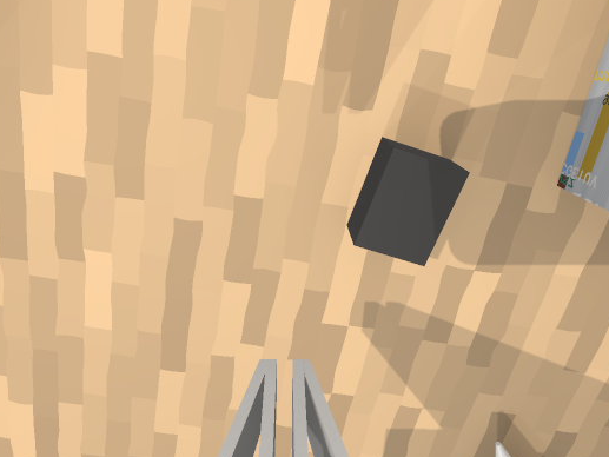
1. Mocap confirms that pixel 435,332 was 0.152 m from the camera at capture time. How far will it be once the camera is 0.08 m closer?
0.072 m
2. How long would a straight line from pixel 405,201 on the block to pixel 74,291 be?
roughly 0.107 m
